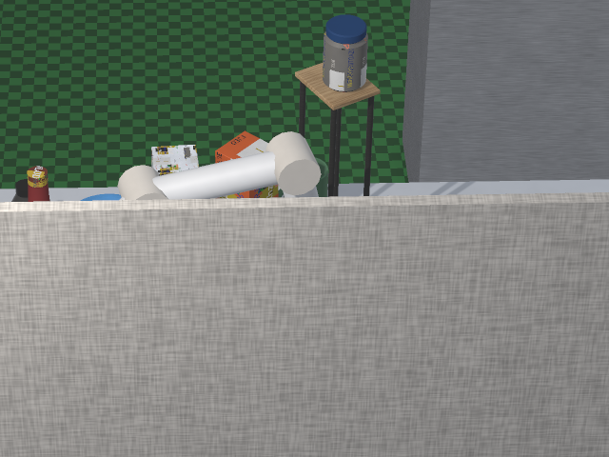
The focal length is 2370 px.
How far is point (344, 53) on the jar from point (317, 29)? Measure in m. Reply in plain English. 2.02 m or so.
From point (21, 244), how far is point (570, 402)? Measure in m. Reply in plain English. I get 0.78 m.
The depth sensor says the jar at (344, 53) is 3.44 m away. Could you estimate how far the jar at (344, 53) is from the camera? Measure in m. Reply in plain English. The depth is 3.44 m.
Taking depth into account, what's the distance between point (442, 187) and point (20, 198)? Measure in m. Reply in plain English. Straight line: 0.69 m.
